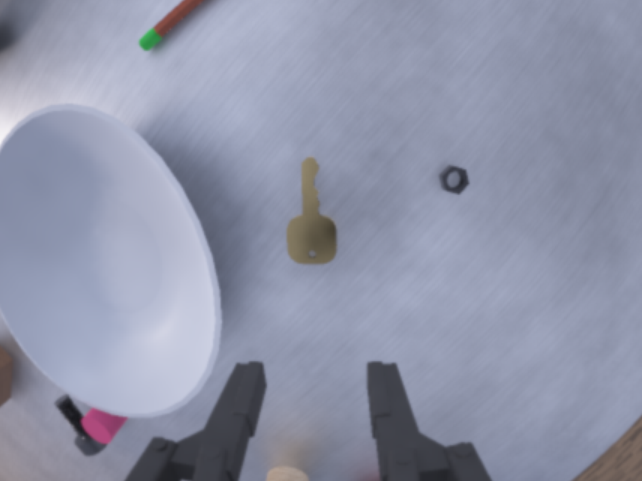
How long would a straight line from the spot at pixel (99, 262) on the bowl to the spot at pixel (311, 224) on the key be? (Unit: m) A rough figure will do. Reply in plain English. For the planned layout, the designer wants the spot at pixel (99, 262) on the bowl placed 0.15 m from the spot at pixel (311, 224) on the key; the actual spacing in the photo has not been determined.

A string stretched from the spot at pixel (99, 262) on the bowl to the spot at pixel (311, 224) on the key would measure 0.13 m.

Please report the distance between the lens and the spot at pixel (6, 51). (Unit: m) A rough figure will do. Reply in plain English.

In camera coordinates, the spot at pixel (6, 51) has a depth of 0.16 m.

